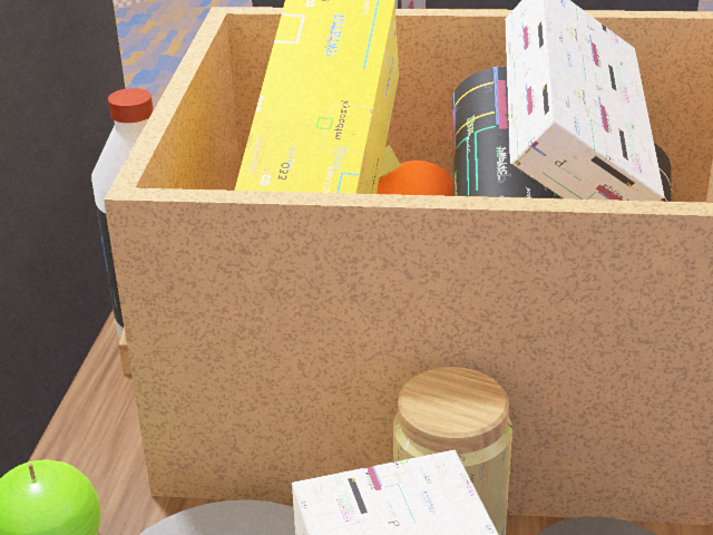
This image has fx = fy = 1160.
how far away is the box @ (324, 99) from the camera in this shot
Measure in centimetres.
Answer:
70.8
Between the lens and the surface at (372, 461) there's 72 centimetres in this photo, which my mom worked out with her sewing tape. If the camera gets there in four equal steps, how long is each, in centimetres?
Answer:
18
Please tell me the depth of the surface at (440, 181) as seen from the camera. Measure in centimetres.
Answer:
81.3
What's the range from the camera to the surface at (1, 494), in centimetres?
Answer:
67.3
